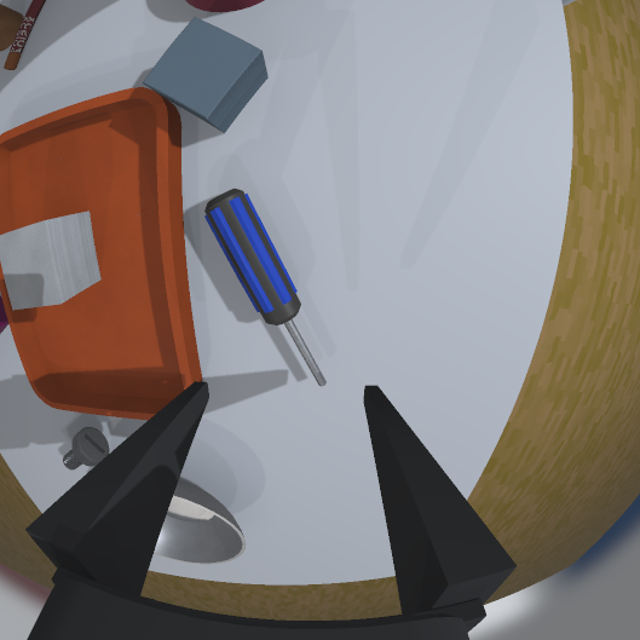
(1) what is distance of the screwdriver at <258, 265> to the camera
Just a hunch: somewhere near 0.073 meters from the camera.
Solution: Approx. 0.147 meters.
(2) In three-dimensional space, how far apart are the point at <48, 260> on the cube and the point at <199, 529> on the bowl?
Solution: Approx. 0.271 meters.
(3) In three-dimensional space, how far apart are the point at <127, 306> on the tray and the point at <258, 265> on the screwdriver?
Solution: Approx. 0.09 meters.
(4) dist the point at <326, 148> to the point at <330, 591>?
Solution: Approx. 2.519 meters.
